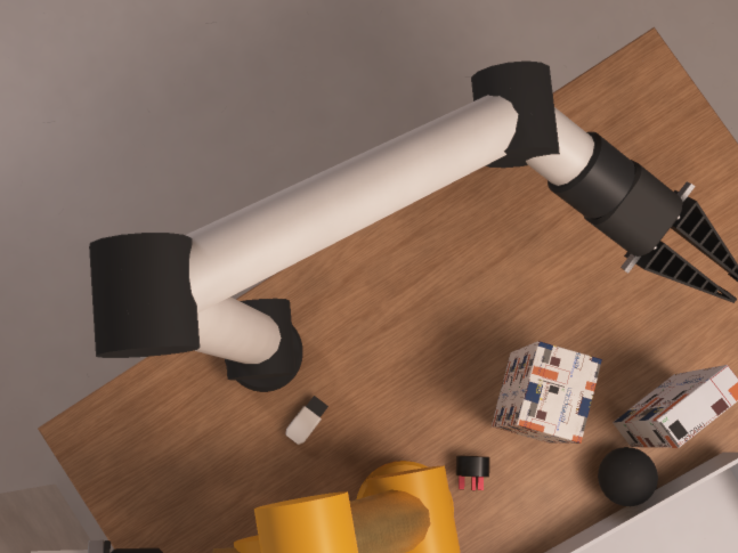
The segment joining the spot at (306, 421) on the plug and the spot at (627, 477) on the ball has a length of 36.5cm.
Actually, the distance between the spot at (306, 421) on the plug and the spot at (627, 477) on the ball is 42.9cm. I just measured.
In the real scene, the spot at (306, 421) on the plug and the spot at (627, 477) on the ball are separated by 42.9cm, point to point.
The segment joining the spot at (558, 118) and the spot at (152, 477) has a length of 75cm.
